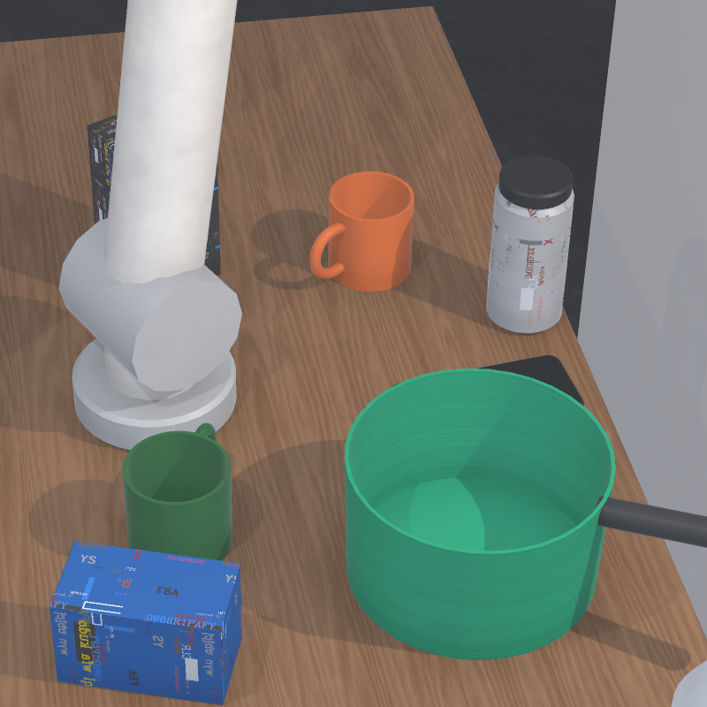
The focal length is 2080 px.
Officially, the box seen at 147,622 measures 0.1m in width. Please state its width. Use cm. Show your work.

Real size: about 10.0 cm (from the question)
No estimate is needed, so the answer is 10.0 cm.
